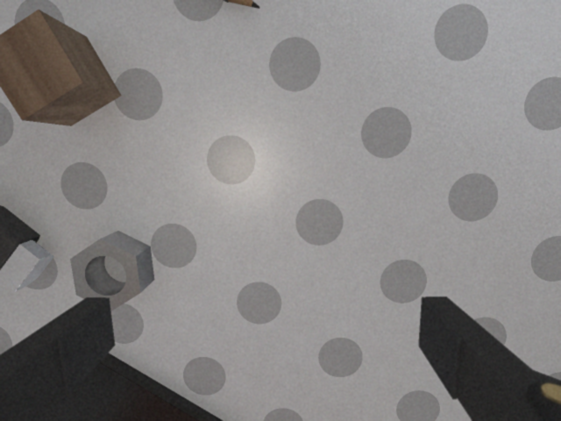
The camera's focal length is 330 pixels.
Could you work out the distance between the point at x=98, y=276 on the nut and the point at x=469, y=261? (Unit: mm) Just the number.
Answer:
191
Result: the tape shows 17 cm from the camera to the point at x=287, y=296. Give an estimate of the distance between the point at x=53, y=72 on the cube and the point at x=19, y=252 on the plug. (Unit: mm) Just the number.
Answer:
86
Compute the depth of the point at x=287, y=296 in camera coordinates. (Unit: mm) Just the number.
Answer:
170
